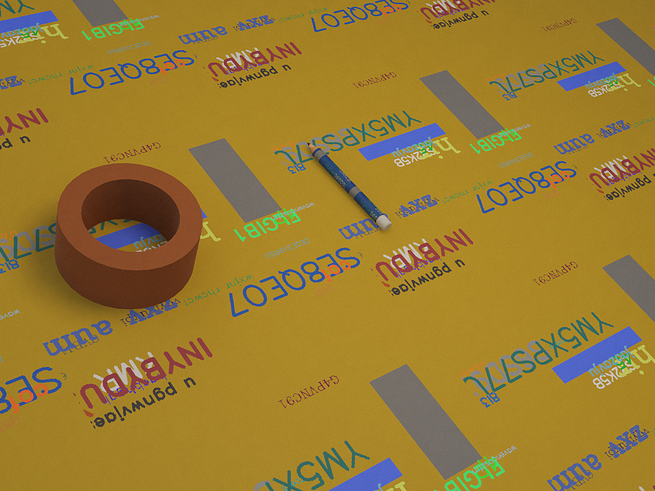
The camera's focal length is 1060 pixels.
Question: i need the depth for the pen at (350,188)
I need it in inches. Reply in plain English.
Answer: Approximately 37.8 inches.

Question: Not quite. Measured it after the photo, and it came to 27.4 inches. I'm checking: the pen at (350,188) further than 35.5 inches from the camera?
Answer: nope

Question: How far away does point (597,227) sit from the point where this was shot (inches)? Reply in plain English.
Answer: Depth: 29 inches.

